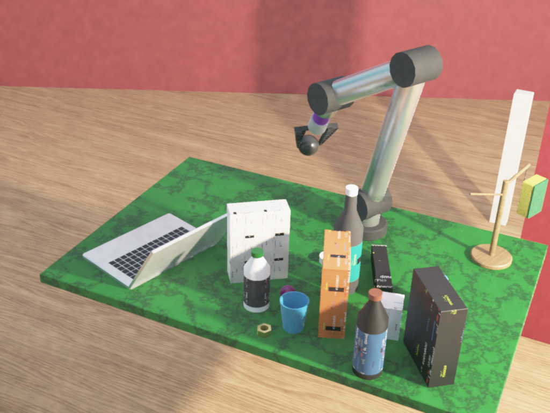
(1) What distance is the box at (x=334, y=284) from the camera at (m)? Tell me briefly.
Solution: The box at (x=334, y=284) is at a depth of 1.81 m.
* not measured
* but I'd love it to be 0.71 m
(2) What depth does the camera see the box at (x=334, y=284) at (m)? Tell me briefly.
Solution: The depth of the box at (x=334, y=284) is 1.81 m.
